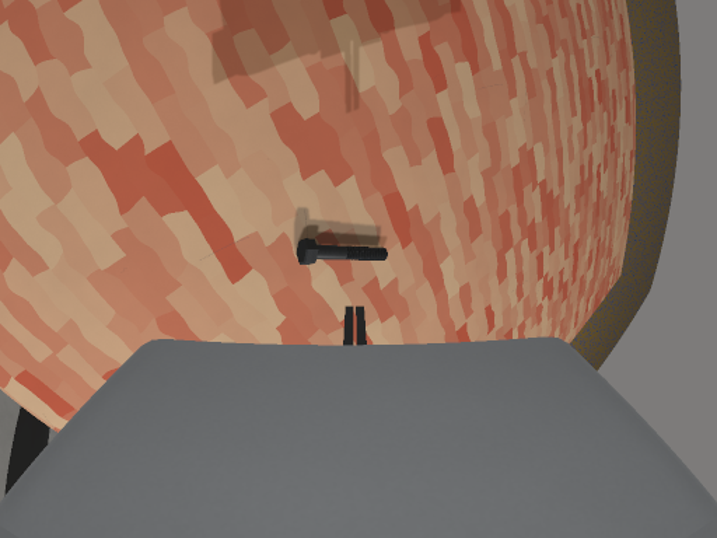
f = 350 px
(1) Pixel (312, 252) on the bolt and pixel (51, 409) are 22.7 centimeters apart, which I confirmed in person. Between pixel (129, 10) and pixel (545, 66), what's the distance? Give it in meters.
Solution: approximately 0.355 metres
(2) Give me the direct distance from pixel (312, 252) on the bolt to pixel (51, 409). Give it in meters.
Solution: 0.227 metres
